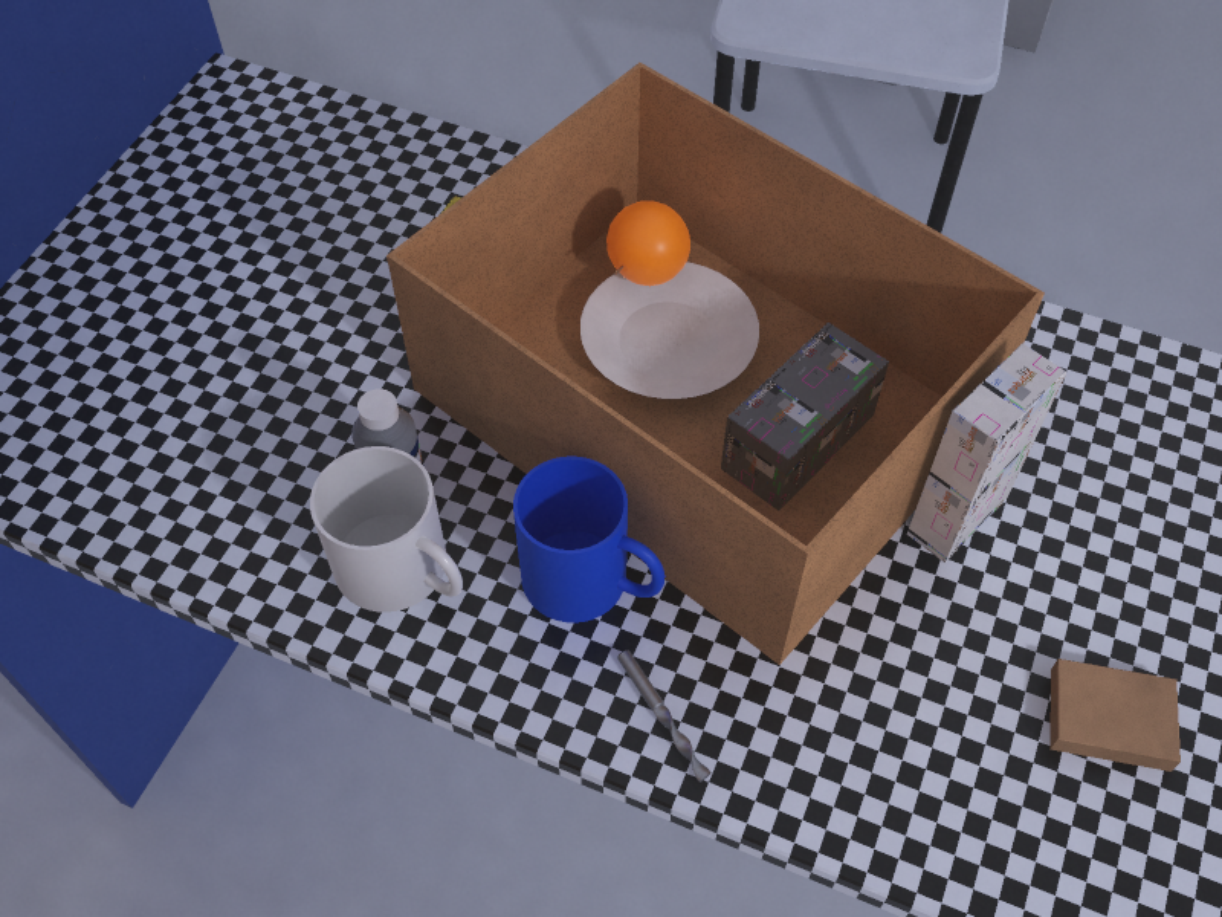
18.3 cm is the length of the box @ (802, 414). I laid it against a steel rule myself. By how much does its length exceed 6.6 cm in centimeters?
11.7
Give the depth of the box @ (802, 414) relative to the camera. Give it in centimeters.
124.5
